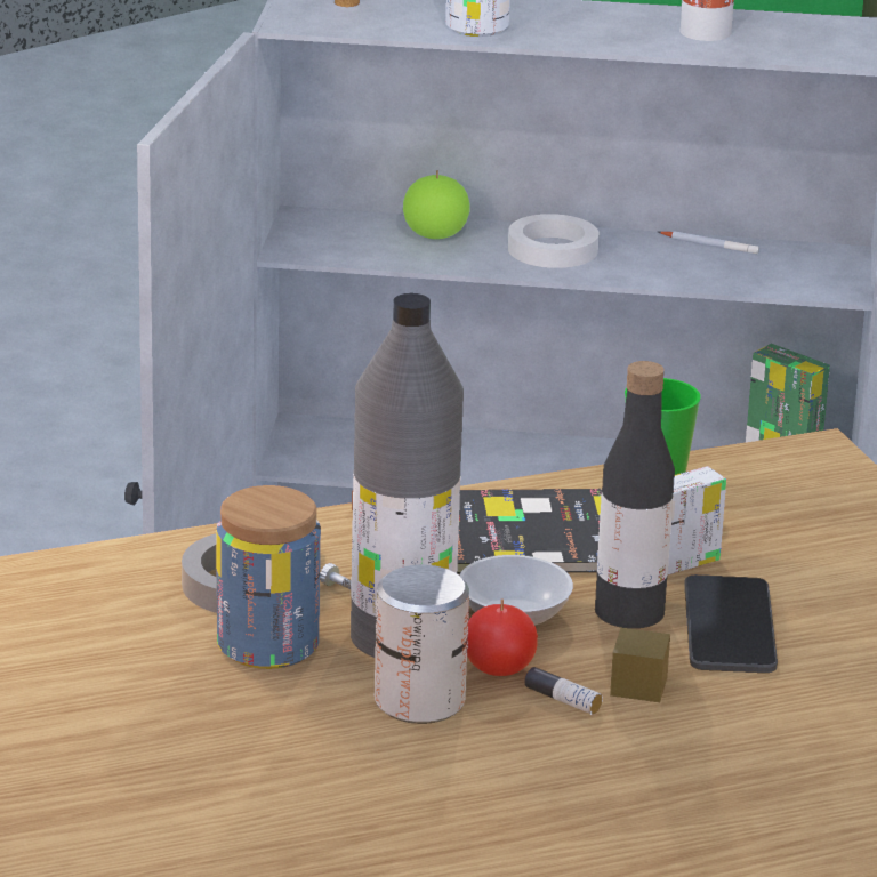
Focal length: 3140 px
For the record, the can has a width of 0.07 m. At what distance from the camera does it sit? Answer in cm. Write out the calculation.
Actual size = 7.0 cm (given)
Edge pixels: (376, 643), (466, 645)
Size in the image = √((466 − 376)² + (645 − 643)²) = 90 px
Distance = focal length × actual size ÷ size in the image = 3140 × 7.0 ÷ 90 = 244.2 cm
